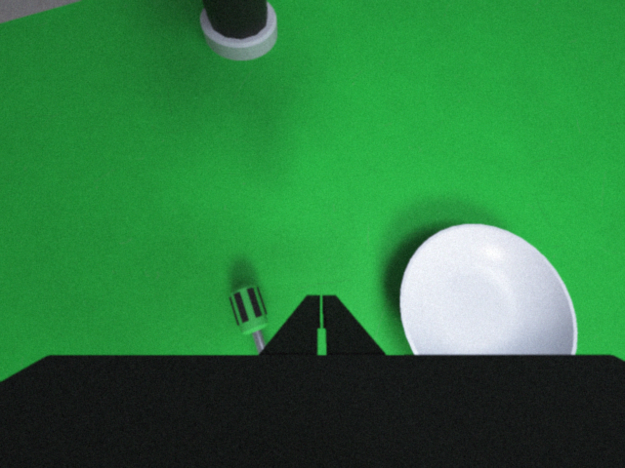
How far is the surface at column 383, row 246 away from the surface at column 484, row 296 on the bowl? 108 mm
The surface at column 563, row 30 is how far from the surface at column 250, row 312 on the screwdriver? 550 mm
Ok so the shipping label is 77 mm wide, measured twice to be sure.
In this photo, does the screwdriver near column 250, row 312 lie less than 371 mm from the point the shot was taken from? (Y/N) Y
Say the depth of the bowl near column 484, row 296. 271 mm
